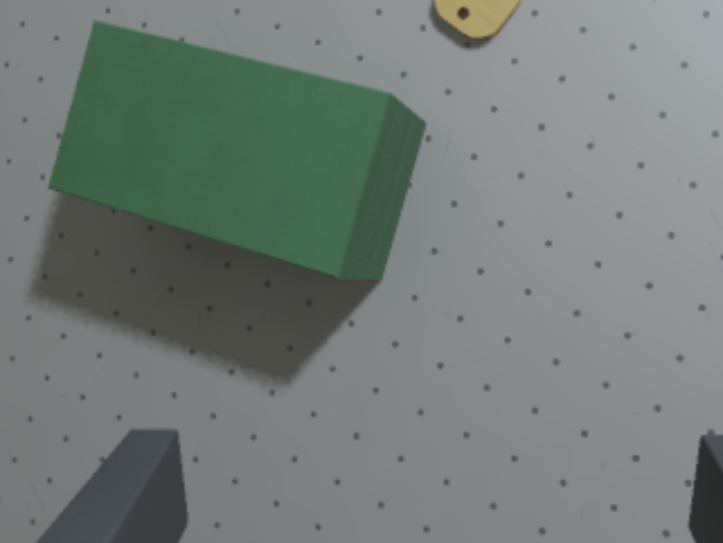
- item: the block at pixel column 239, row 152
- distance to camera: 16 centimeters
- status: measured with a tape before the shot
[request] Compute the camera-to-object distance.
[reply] 16 centimeters
